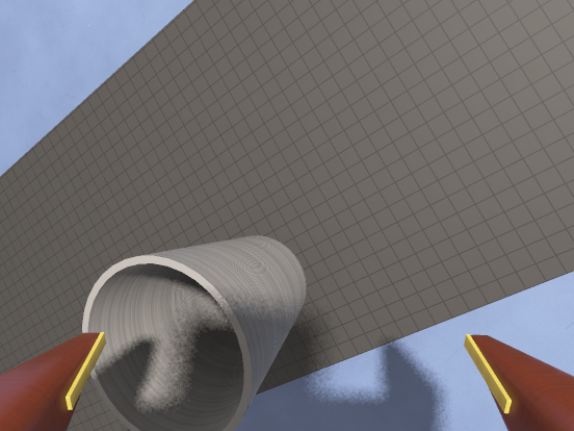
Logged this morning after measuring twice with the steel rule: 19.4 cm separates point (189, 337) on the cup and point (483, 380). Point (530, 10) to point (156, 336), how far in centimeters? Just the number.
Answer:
29.5
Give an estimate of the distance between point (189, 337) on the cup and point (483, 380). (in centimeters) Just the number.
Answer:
19.4
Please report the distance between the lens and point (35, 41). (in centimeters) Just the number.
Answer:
39.8
